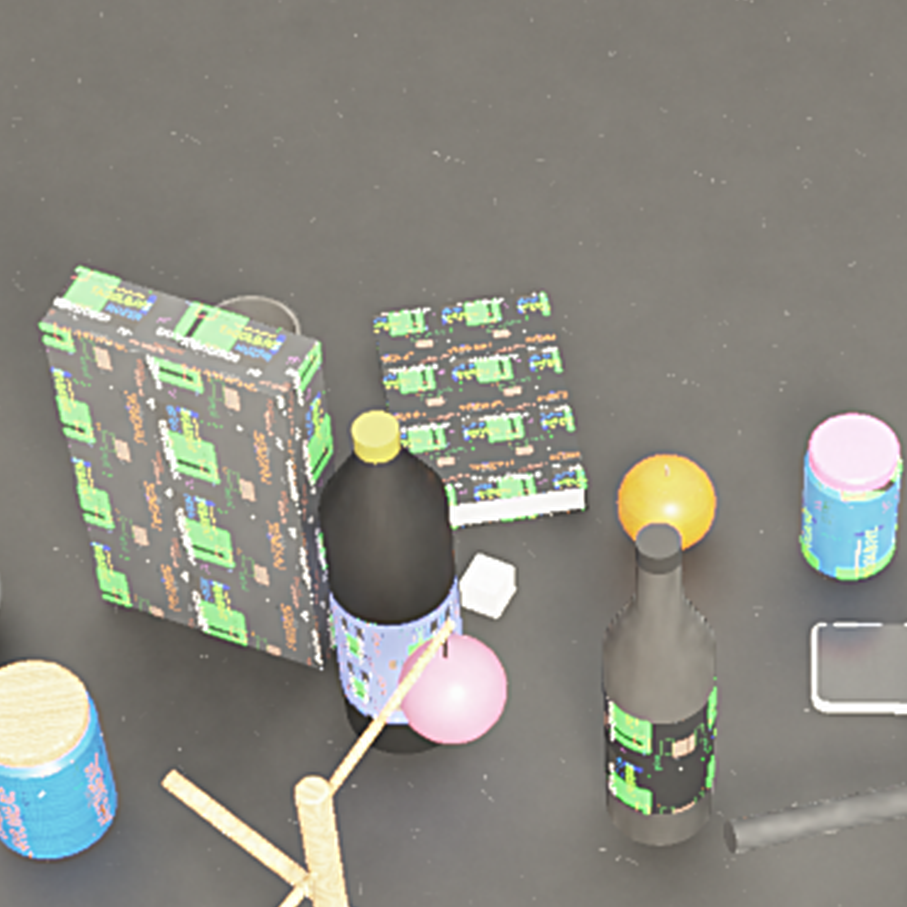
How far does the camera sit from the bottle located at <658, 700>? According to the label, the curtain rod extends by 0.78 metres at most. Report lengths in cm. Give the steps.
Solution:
Actual size ≈ 7.3 cm
Opposite edges: (605, 683), (715, 683)
Size in the image = 715 - 605 = 110 px
Focal length ≈ 3190 px
Distance = focal length · actual size / size in the image = 3190 · 7.3 / 110 = 211.7 cm
